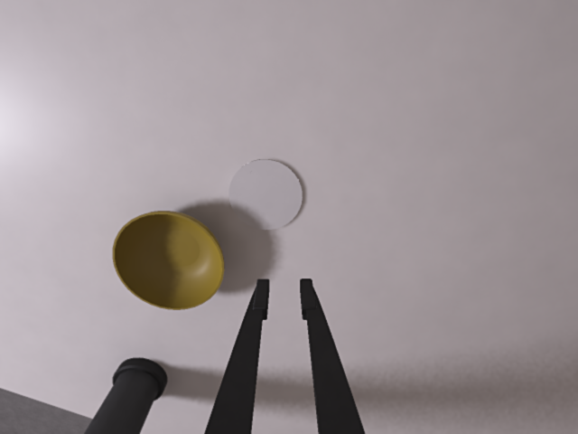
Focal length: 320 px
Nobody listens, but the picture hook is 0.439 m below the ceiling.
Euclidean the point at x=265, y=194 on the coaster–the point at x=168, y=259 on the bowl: 0.182 m
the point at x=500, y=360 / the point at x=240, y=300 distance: 0.453 m
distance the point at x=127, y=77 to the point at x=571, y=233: 0.635 m
